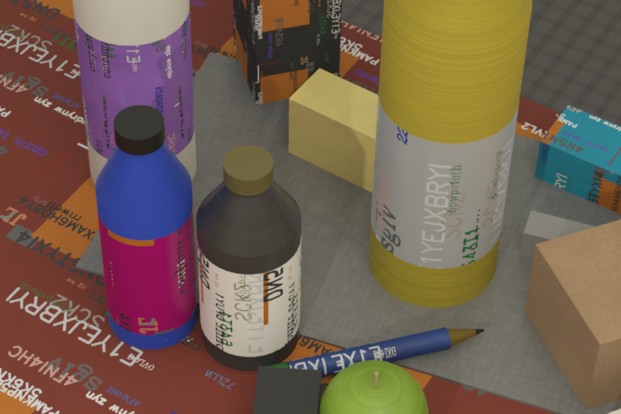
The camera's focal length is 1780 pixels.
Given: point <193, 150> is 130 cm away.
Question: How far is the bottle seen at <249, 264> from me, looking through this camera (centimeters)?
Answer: 111.7

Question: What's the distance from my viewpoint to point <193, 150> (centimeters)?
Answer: 130

